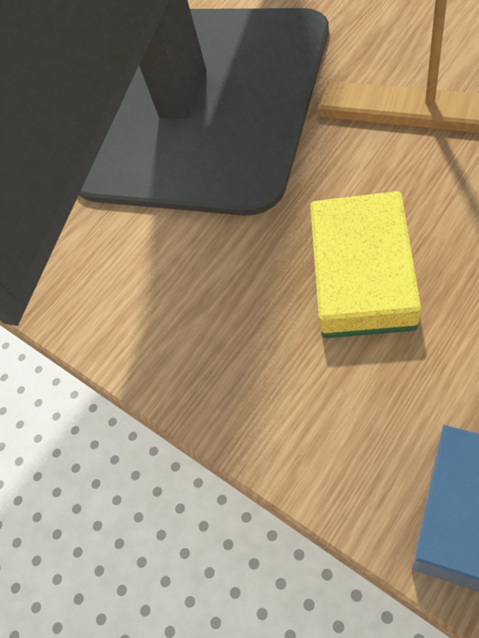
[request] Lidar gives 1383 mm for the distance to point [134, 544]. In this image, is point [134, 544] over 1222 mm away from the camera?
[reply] Yes.
